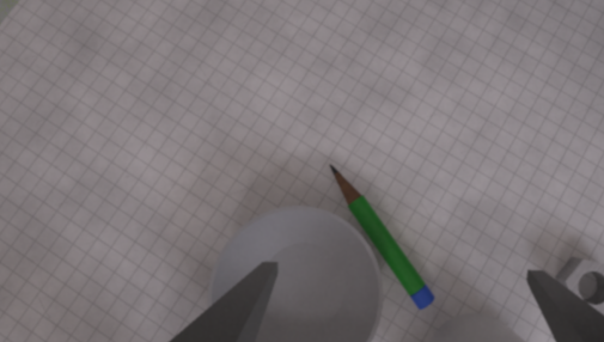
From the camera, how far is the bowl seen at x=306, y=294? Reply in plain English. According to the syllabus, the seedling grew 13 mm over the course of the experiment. The depth at the bowl seen at x=306, y=294 is 371 mm.
